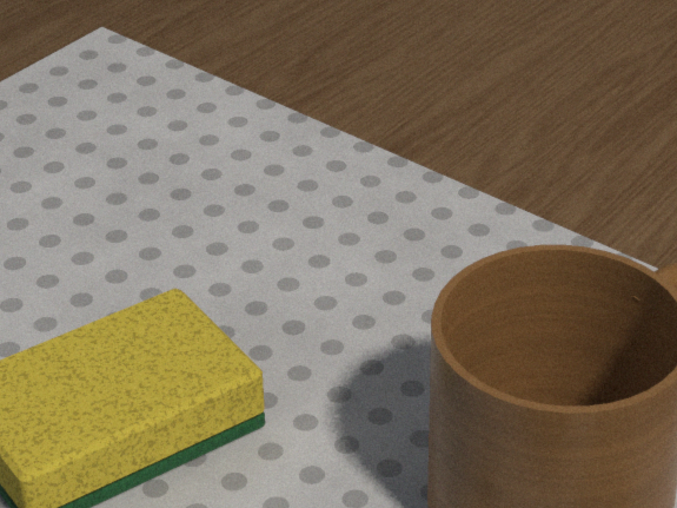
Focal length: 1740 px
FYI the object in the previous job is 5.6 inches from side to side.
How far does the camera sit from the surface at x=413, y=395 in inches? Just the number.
25.5
